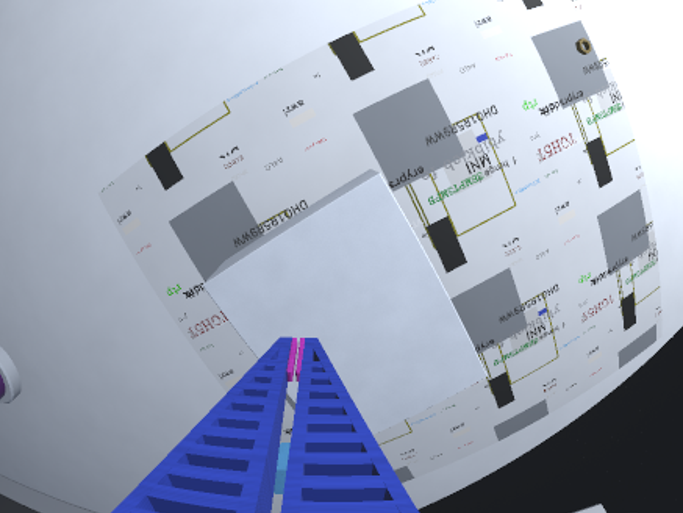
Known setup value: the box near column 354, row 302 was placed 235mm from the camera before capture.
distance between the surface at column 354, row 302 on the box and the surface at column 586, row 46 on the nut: 297mm
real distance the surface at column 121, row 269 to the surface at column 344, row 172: 211mm
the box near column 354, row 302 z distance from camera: 235mm
